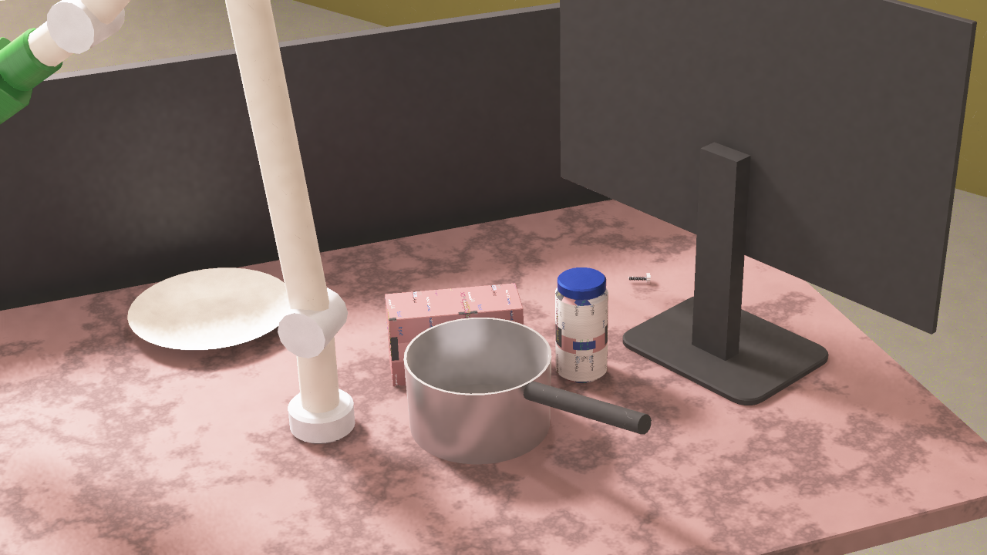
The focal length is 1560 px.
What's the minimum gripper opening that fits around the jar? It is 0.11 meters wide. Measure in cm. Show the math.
Actual span ≈ 11.0 cm (given)
There's nothing to calculate: the width is 11.0 cm.
